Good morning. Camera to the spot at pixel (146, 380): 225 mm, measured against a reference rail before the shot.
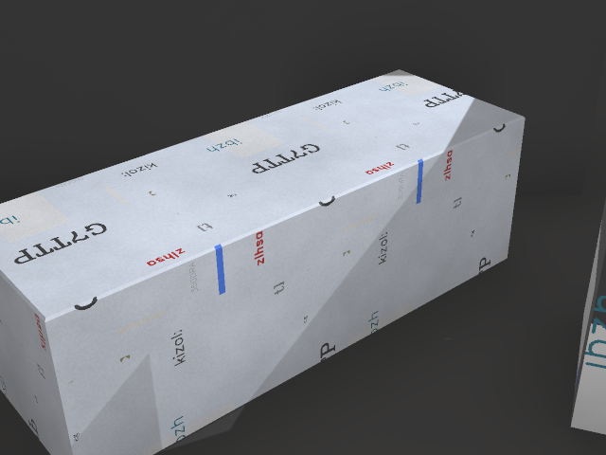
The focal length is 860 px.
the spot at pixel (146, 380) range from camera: 225 mm
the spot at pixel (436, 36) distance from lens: 326 mm
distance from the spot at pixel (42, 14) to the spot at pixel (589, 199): 232 mm
